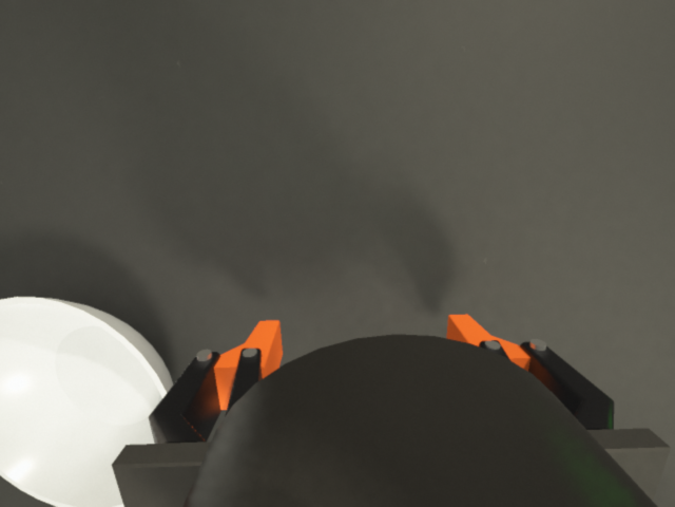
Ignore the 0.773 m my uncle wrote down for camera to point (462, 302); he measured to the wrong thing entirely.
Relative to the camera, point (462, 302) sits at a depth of 0.147 m.
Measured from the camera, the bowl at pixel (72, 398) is 0.181 m away.
